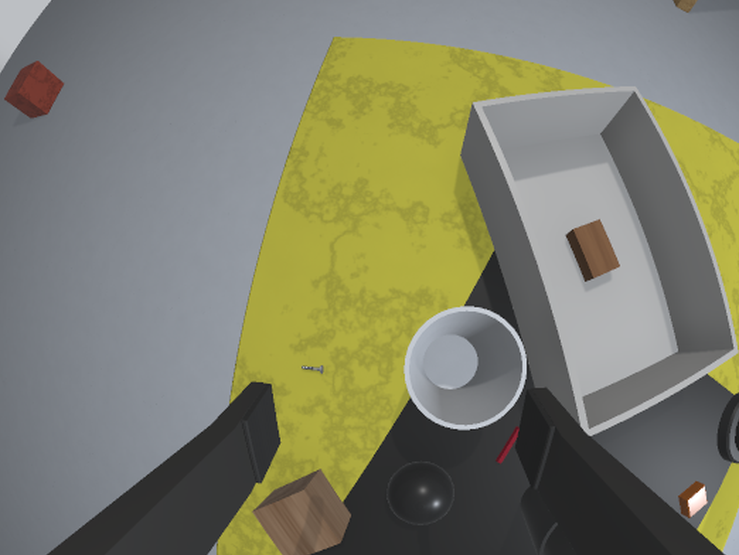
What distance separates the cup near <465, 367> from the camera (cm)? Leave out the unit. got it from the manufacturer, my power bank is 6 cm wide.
30.2
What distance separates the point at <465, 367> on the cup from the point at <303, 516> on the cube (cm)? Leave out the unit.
18.9
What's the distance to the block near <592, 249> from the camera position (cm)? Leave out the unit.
29
